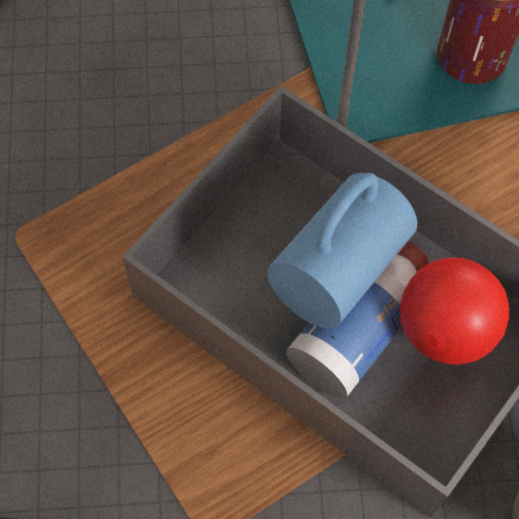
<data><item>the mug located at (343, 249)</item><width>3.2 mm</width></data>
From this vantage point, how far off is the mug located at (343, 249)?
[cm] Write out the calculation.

3.2 mm can't be right, so I'll go by the picture.
Actual span ≈ 6.4 cm
Endpoints: (310, 220), (377, 277)
Span in the image = √((377 - 310)² + (277 - 220)²) = 88 px
Focal length ≈ 1030 px
Distance from the camera = focal length · actual span / span in the image = 1030 · 6.4 / 88 = 74.9 cm
